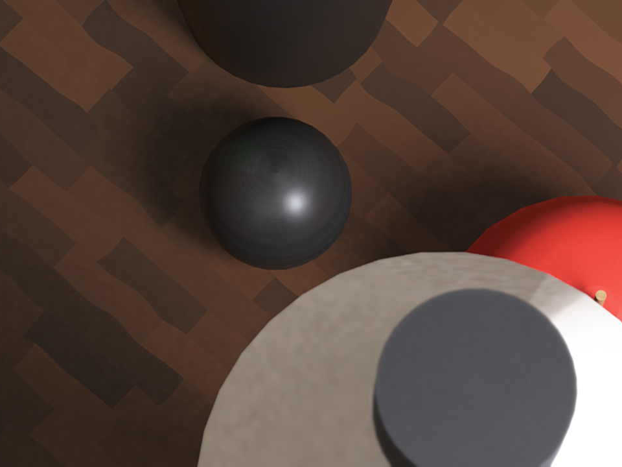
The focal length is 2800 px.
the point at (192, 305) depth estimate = 74 cm
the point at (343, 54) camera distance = 74 cm
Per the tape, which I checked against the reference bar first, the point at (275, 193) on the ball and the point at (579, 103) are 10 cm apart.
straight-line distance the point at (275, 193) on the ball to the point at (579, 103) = 10 cm
